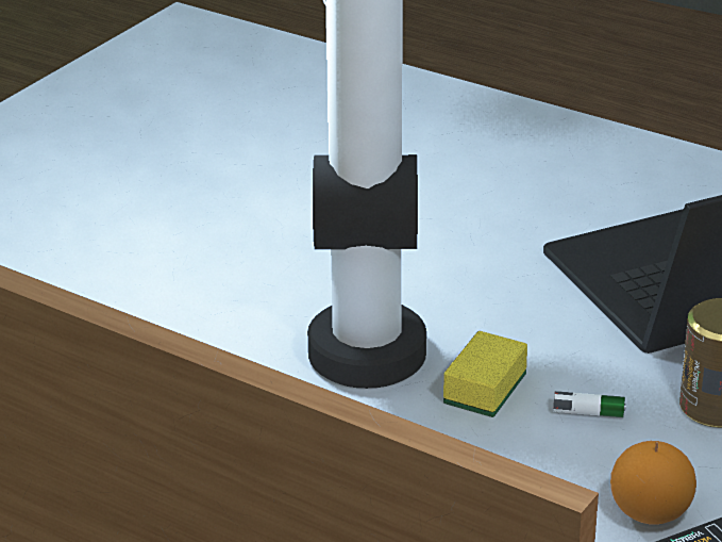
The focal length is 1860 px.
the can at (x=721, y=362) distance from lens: 1.8 m
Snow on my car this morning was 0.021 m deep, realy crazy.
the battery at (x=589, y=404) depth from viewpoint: 1.85 m
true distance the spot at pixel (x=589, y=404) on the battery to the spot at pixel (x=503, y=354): 0.1 m
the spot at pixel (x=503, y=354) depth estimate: 1.89 m
